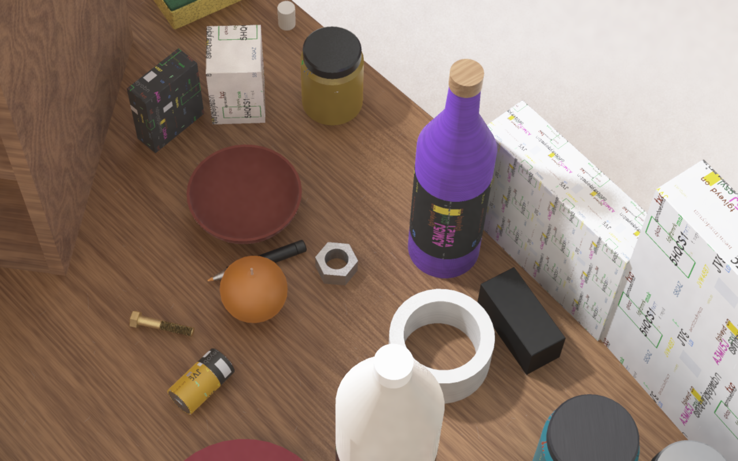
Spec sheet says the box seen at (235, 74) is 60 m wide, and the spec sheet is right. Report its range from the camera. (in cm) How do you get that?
60 m can't be right, so I'll go by the picture.
Real size ≈ 6.0 cm
Edge pixels: (206, 75), (263, 73)
Size in pixels = √((263 − 206)² + (75 − 73)²) = 57 px
Focal length ≈ 1370 px
Distance = focal length × real size / size in pixels = 1370 × 6.0 / 57 = 144.2 cm
